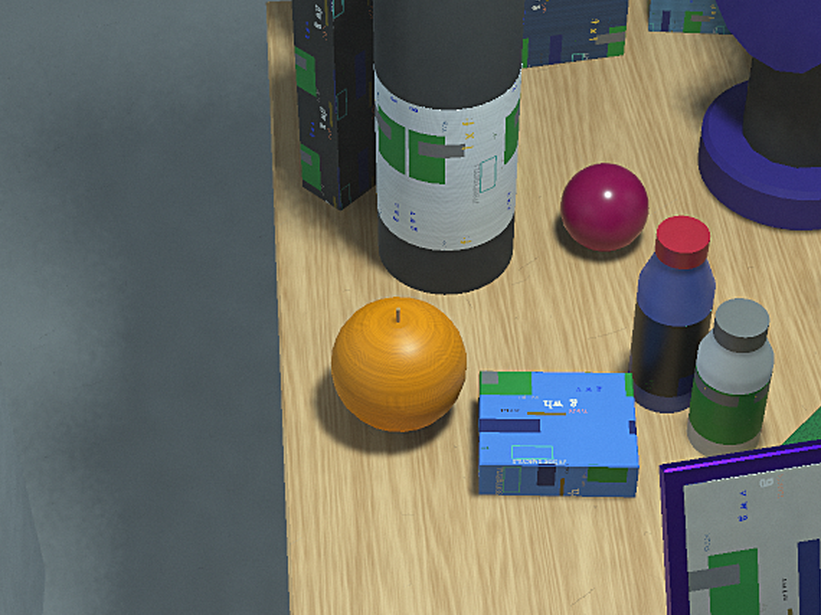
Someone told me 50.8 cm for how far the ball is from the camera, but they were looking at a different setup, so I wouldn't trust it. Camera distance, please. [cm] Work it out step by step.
Actual size ≈ 5.5 cm
Edge pixels: (573, 176), (635, 237)
Size in pixels = √((635 − 573)² + (237 − 176)²) = 87 px
Focal length ≈ 1970 px
Distance = focal length × actual size ÷ size in pixels = 1970 × 5.5 ÷ 87 = 124.5 cm
